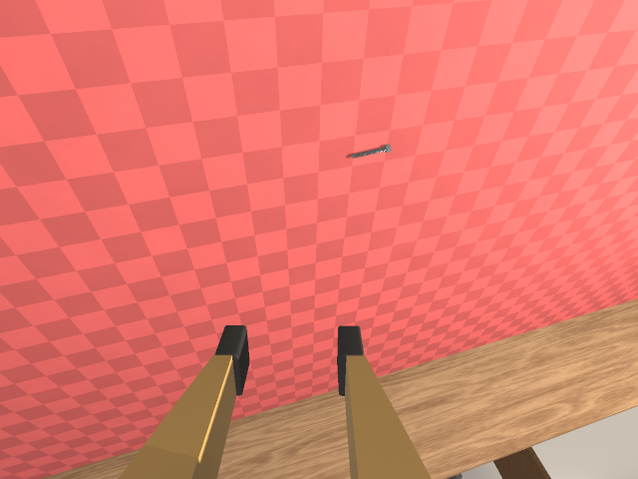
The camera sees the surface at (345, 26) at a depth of 25.1 cm.
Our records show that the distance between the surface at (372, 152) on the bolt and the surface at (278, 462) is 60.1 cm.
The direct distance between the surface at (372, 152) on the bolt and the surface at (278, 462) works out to 60.1 cm.
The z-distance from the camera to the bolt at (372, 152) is 35.9 cm.
